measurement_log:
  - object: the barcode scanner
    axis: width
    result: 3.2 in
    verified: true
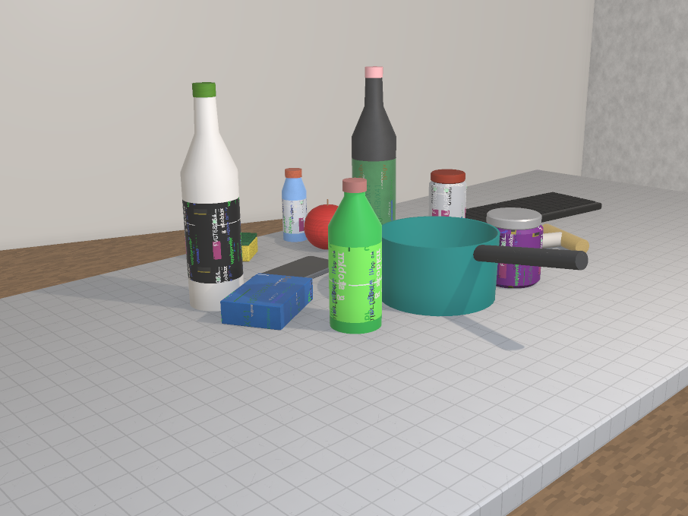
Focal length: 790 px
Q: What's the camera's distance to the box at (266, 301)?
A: roughly 40 in
